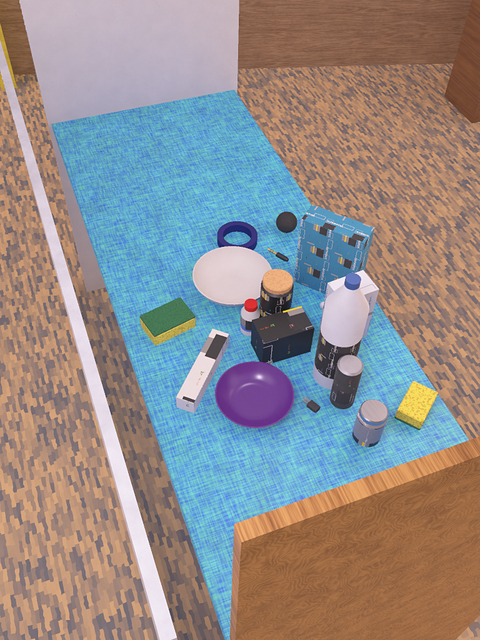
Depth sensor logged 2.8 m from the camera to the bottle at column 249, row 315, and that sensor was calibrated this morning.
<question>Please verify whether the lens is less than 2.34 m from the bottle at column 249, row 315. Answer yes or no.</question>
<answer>No</answer>
